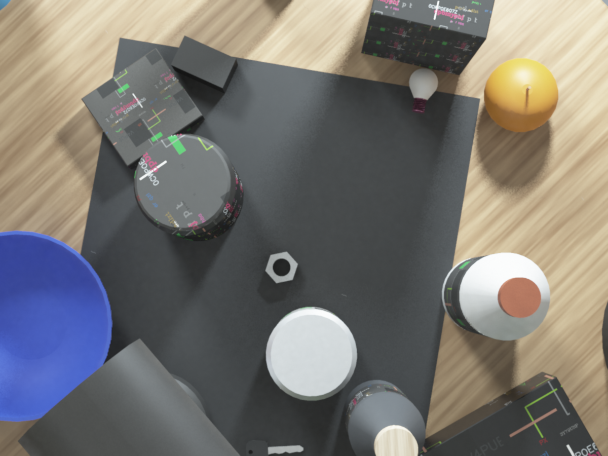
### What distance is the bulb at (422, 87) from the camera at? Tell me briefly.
Estimated at 1.031 meters.

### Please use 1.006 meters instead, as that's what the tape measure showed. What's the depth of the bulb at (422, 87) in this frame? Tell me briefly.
It's 1.006 meters.

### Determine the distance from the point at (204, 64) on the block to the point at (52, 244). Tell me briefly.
I get 0.203 meters.

